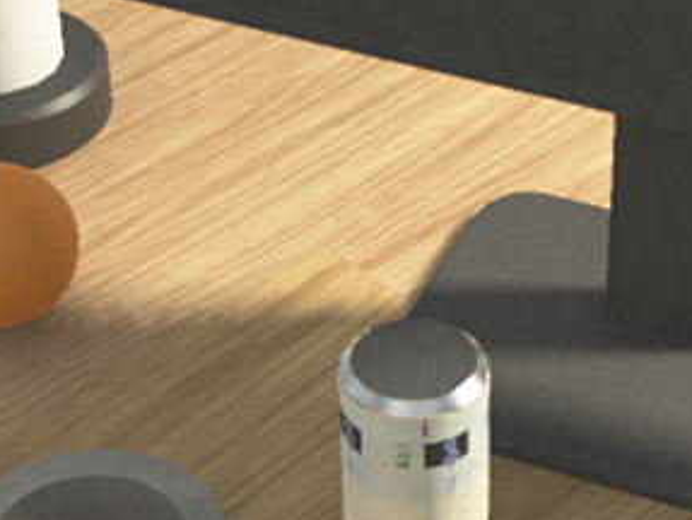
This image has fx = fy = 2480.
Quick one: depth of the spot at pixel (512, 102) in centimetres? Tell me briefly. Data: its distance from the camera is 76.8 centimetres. Depth: 76.8 centimetres.
